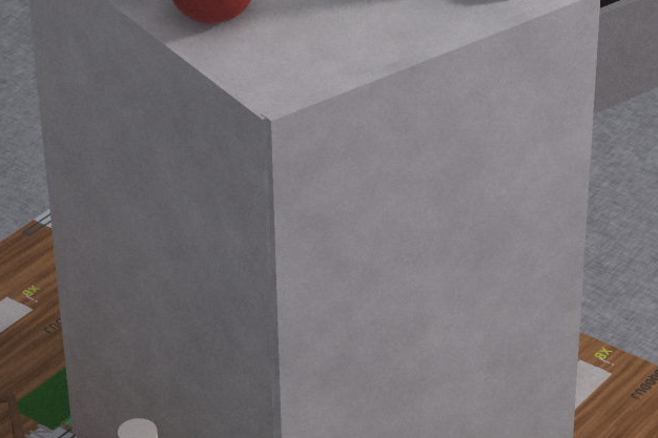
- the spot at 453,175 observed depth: 1.8 meters
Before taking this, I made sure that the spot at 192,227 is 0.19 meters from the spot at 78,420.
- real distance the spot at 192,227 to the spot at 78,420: 0.19 meters
